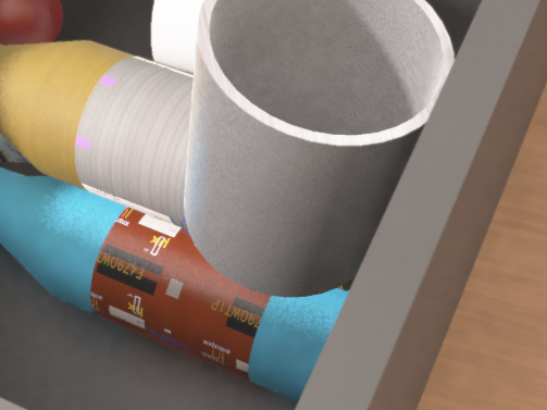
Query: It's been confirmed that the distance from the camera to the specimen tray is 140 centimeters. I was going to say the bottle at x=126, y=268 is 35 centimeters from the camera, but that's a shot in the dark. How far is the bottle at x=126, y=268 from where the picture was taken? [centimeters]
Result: 35.1 centimeters or so.
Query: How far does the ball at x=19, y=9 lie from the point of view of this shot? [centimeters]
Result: Close to 40.5 centimeters.
